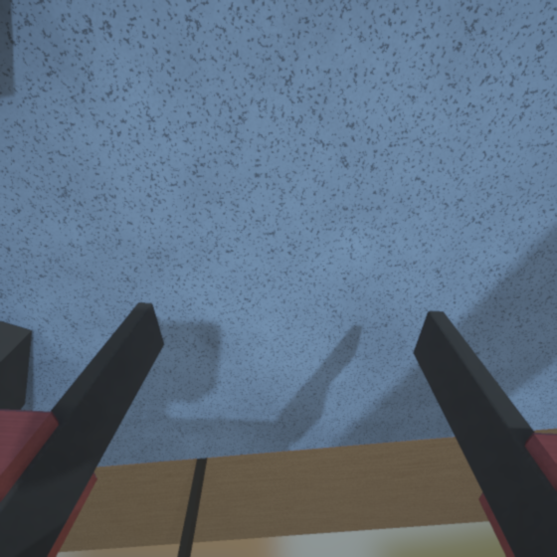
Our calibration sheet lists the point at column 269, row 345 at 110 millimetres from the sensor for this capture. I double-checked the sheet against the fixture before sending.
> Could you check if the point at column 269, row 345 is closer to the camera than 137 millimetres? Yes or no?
yes
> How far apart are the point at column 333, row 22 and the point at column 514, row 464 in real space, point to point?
88 millimetres
